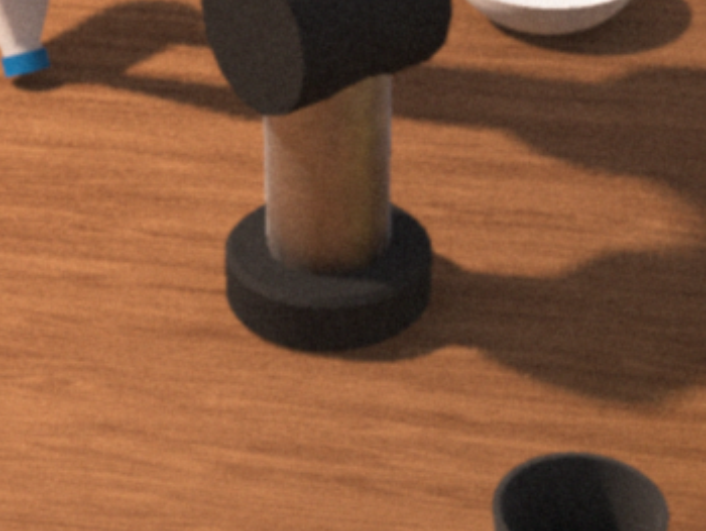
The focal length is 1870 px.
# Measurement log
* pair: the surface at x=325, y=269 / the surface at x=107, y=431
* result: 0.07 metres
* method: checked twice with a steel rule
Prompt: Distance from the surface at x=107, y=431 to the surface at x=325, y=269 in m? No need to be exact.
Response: The 3D distance between the surface at x=325, y=269 and the surface at x=107, y=431 comes to 0.07 metres.

